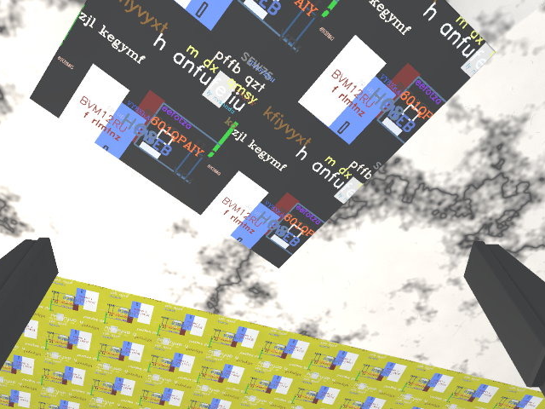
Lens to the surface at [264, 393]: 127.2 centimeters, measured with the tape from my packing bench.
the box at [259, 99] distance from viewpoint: 20.5 centimeters.
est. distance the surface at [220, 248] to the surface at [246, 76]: 15.4 centimeters.
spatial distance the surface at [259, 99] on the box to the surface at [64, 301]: 107.9 centimeters.
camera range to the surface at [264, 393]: 127.2 centimeters.
